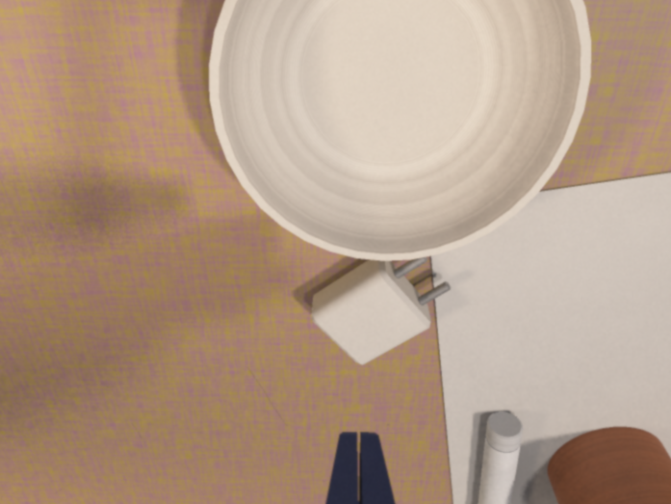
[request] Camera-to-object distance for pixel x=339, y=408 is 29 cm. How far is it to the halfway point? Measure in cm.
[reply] It works out to 14.5 cm.
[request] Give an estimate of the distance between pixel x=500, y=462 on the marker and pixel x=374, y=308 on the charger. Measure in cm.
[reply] It comes to 13 cm.
